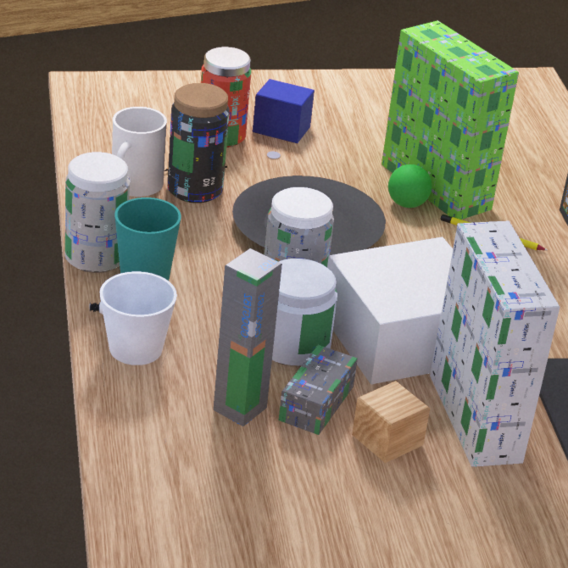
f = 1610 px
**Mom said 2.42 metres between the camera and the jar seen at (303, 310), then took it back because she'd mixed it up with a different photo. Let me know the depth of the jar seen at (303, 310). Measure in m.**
1.78 metres

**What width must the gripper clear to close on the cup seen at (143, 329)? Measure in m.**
0.07 metres

